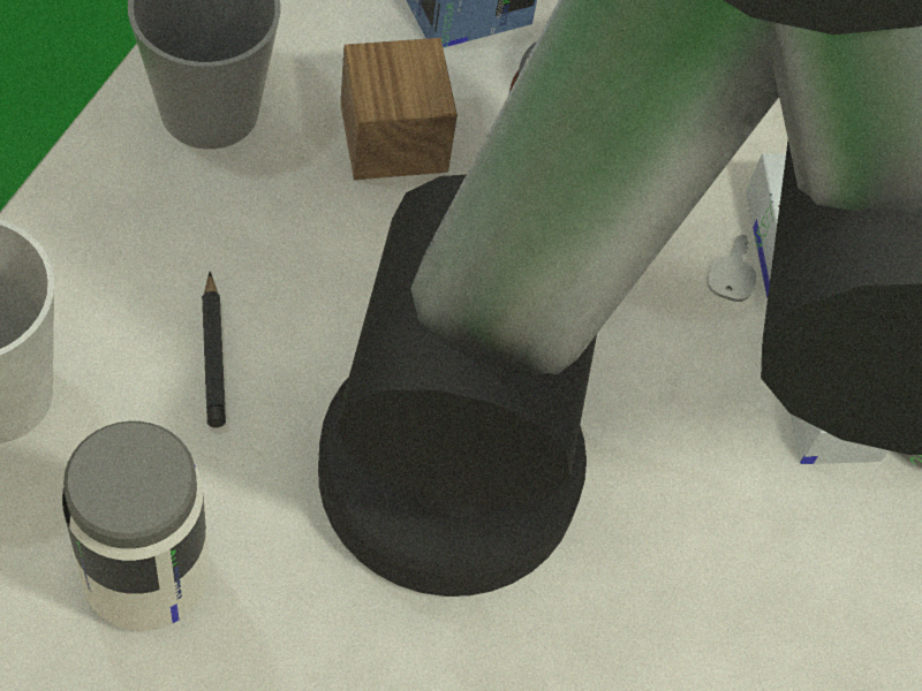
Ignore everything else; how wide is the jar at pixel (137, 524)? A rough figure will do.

0.06 meters

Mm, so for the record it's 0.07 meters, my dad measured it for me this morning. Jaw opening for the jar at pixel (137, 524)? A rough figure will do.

0.07 meters

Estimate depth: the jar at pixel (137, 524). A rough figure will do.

0.85 meters

